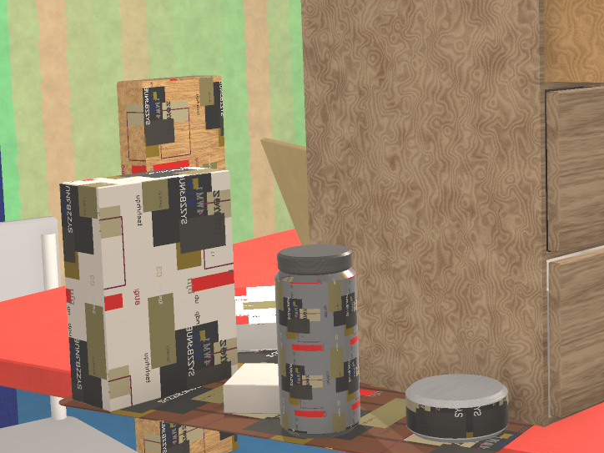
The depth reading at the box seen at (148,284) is 115.1 cm.
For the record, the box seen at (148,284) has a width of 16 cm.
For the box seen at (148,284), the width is 16 cm.
